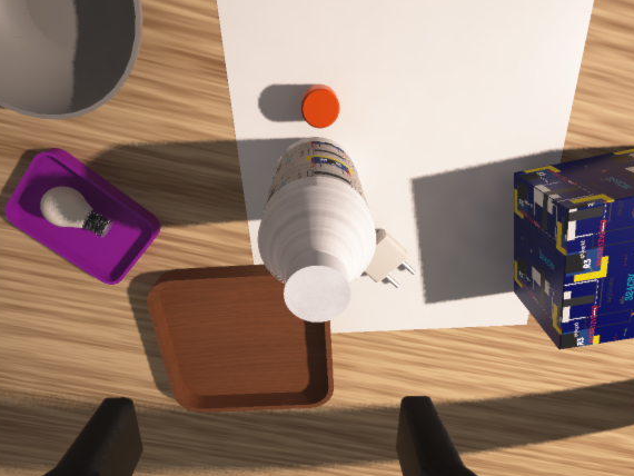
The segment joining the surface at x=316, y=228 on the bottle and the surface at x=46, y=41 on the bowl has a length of 251 millimeters.
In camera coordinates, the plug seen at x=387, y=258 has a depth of 358 millimeters.
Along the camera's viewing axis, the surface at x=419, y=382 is 440 millimeters out.
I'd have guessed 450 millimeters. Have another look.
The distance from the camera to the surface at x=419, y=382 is 440 millimeters.
